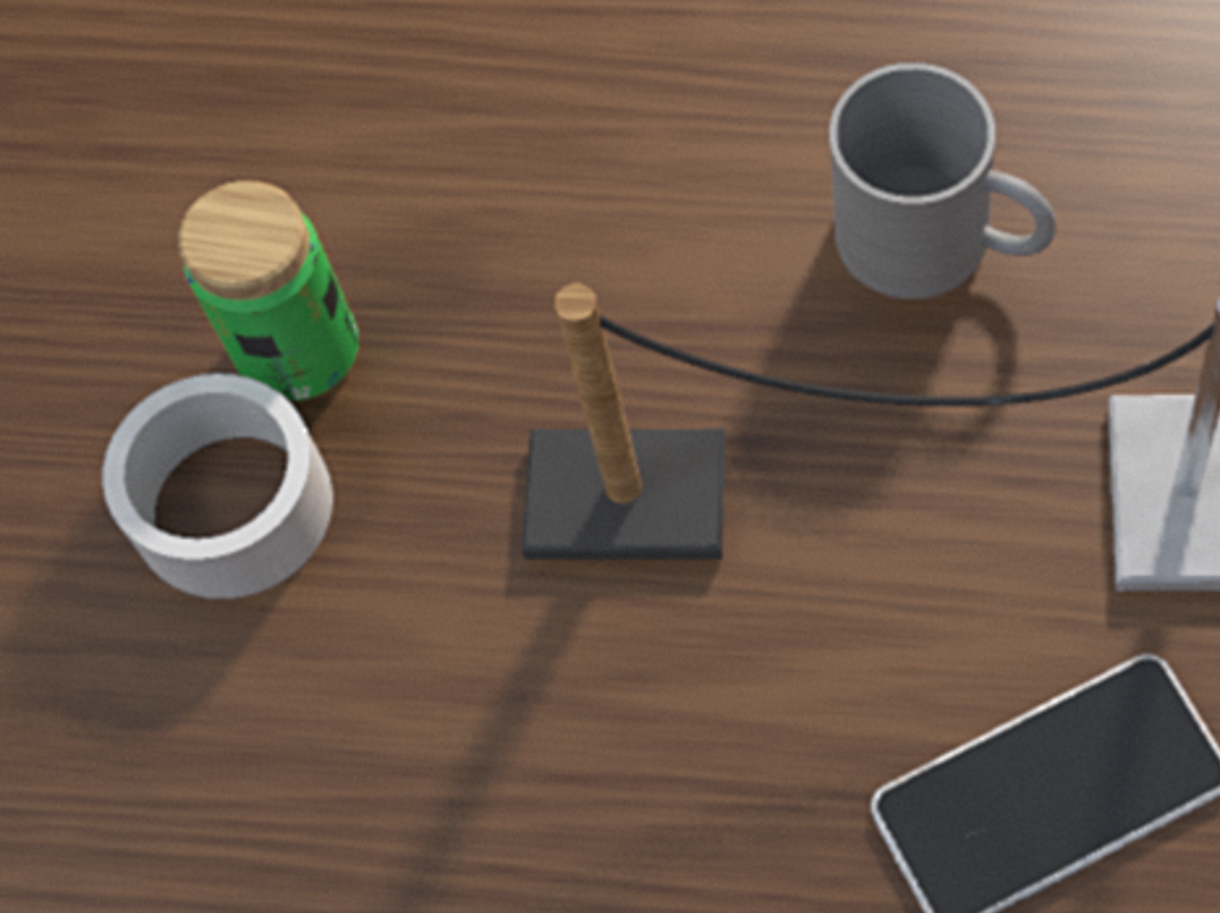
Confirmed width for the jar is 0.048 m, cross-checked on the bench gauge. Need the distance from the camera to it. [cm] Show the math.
Real size = 4.8 cm (your figure)
Opposite edges: (210, 319), (325, 262)
Size in pixels = √((325 − 210)² + (319 − 262)²) = 128 px
Focal length ≈ 2350 px
Depth = focal length × real size ÷ size in pixels = 2350 × 4.8 ÷ 128 = 88.1 cm
